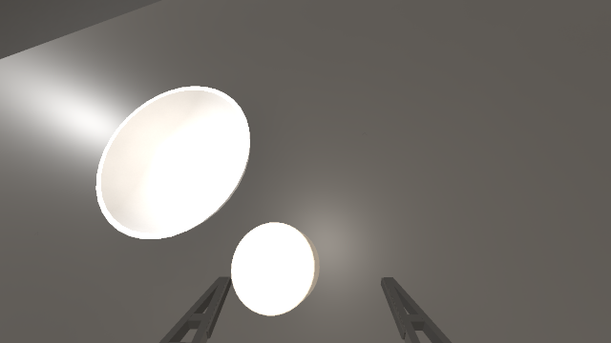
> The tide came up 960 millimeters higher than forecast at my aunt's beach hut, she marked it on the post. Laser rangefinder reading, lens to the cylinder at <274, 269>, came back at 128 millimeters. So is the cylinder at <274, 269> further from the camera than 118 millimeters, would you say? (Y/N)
Y
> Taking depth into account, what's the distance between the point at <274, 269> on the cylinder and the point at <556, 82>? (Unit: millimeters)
227
